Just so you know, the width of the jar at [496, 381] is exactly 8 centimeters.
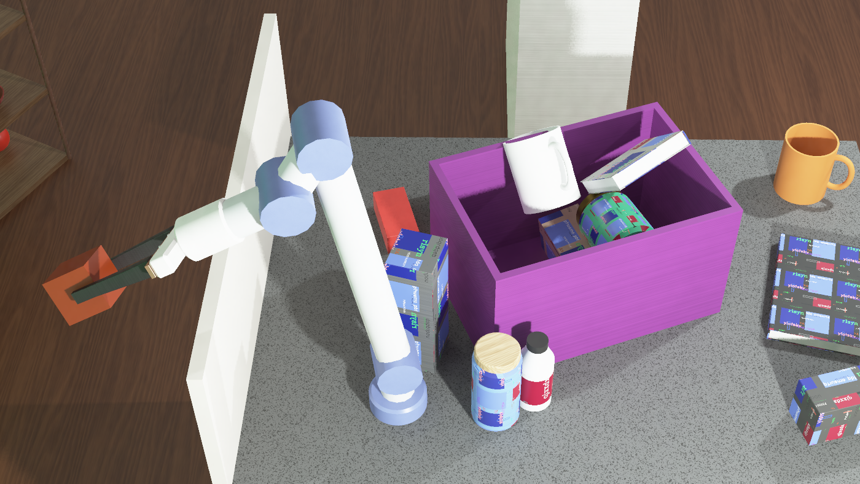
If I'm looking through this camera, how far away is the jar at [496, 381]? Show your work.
Real size ≈ 8.0 cm (given)
Endpoints: (472, 381), (520, 382)
Size in the image = √((520 - 472)² + (382 - 381)²) = 48 px
Focal length ≈ 1240 px
Depth = focal length · real size / size in the image = 1240 · 8.0 / 48 = 206.7 cm
